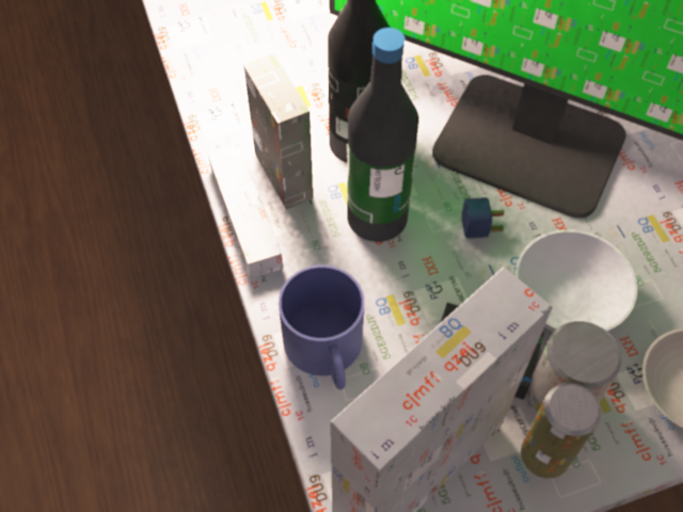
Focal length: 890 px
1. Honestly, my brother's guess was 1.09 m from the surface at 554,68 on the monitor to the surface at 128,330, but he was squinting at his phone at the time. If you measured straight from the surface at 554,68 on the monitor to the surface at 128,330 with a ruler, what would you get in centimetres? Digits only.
113.6
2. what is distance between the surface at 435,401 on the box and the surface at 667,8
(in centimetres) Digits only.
49.6
